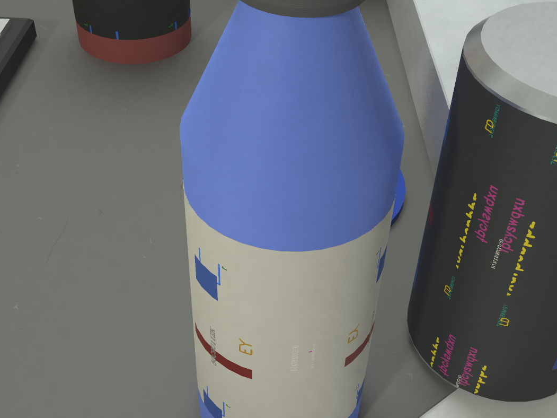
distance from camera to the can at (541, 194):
0.199 m.
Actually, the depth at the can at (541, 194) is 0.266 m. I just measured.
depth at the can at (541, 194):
0.266 m.
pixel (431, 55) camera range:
0.487 m.
